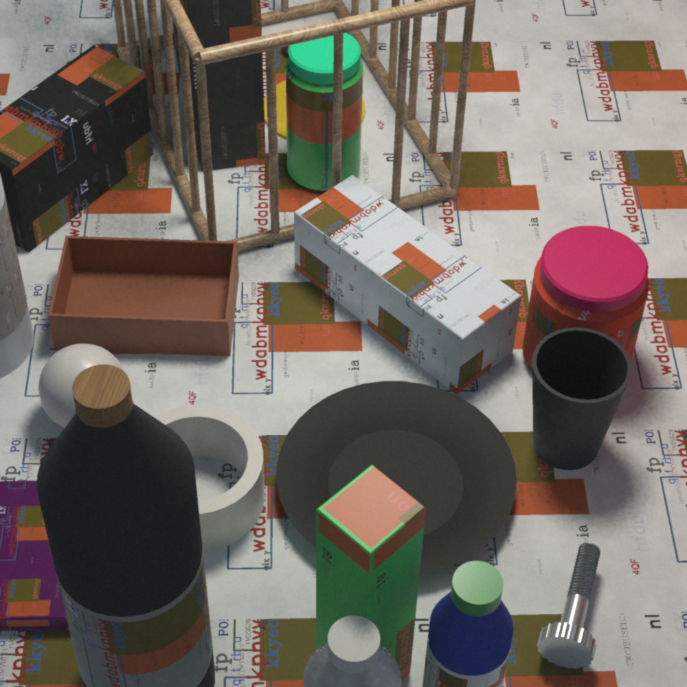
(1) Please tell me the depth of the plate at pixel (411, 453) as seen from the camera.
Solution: Somewhere near 45.1 in.
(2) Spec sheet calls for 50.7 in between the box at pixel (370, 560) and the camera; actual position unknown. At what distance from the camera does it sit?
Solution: That's 33.9 in.
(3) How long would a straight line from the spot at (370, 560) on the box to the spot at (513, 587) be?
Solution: They're about 9.5 in apart.
